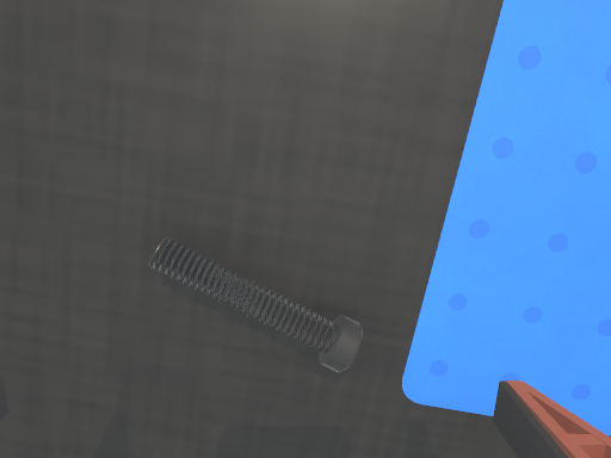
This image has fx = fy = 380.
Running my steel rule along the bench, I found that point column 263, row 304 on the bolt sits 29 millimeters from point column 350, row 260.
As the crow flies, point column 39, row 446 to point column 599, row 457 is 165 millimeters.
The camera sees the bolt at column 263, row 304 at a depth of 106 millimeters.
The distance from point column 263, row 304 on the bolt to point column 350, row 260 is 29 millimeters.
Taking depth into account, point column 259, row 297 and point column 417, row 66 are 76 millimeters apart.
